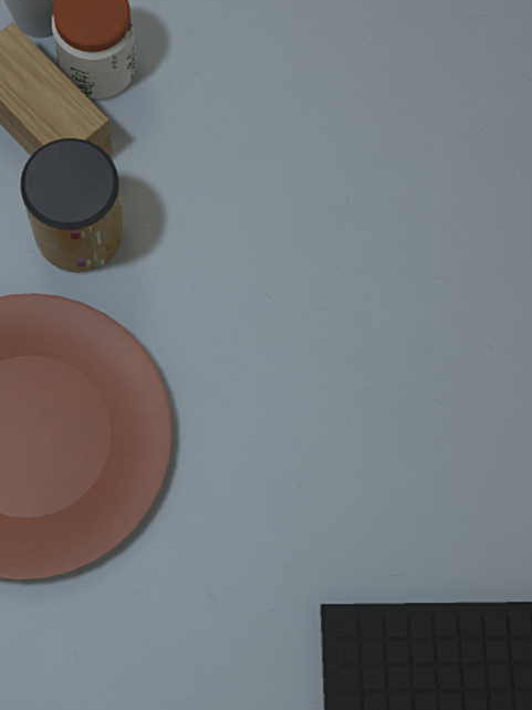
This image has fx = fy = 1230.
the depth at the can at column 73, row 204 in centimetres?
91.2 cm

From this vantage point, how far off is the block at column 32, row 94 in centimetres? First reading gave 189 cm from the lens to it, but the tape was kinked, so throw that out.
98.1 cm

